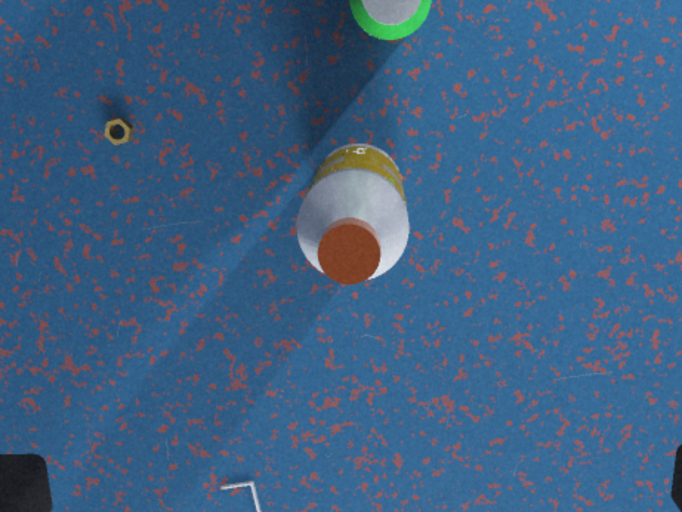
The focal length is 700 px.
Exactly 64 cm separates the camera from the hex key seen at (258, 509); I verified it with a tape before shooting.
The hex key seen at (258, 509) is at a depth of 64 cm.
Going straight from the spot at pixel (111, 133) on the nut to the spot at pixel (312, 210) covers 22 cm.
